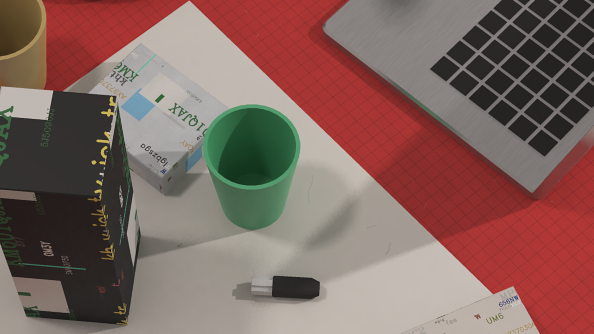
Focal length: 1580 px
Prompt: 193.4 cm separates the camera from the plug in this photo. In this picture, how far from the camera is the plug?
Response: 193.4 cm

